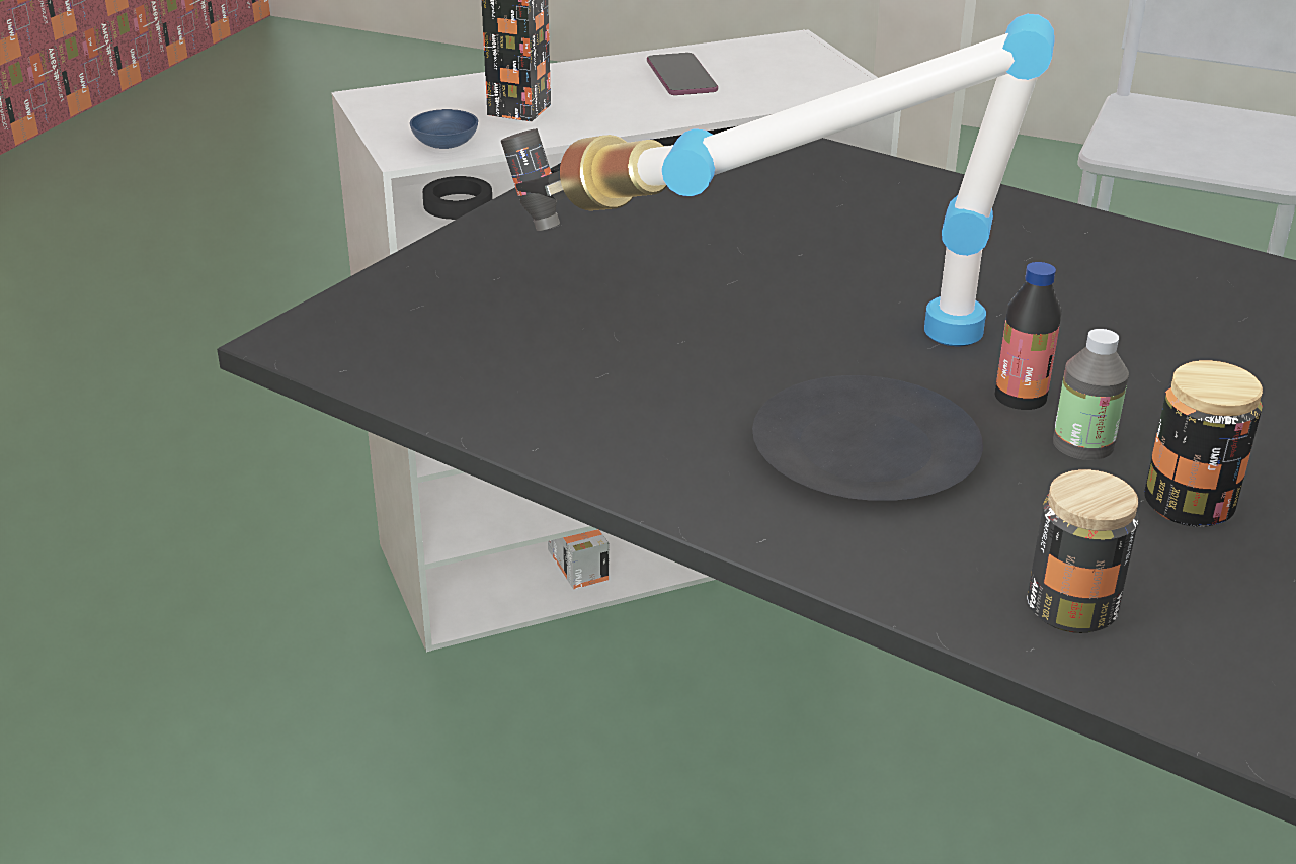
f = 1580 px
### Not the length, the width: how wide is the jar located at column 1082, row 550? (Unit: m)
Approximately 0.08 m.

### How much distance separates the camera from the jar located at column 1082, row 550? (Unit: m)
Approximately 1.35 m.

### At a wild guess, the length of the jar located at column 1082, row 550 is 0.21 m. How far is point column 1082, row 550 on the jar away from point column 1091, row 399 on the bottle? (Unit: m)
Approximately 0.29 m.

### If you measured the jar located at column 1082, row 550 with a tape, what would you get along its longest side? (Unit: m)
Approximately 0.14 m.

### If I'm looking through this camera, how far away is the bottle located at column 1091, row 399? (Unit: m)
Approximately 1.6 m.

